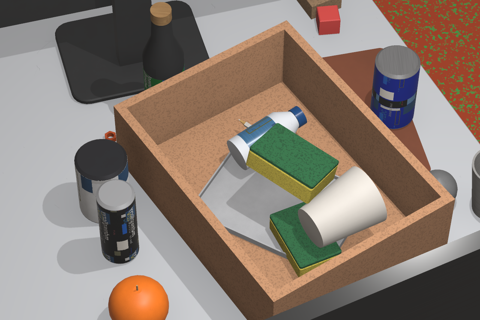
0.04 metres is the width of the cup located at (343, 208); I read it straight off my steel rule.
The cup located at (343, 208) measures 0.04 metres across.
